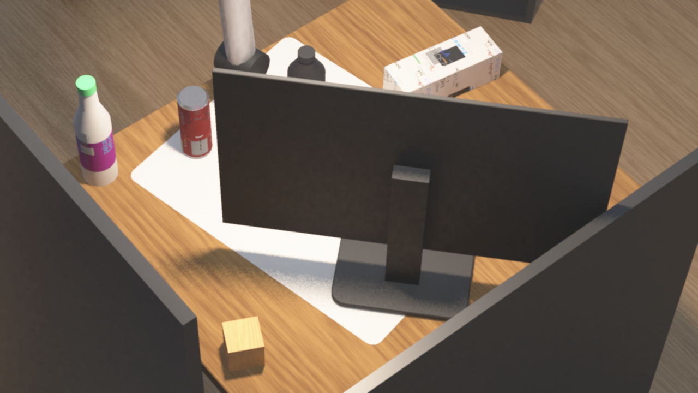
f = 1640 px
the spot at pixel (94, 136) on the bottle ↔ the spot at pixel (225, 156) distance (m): 0.28
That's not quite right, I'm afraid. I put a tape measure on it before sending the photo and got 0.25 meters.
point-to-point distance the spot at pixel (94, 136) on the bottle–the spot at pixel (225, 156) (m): 0.25
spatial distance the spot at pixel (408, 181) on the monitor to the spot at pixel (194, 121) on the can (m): 0.41
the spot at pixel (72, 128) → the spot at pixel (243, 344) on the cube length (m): 1.36
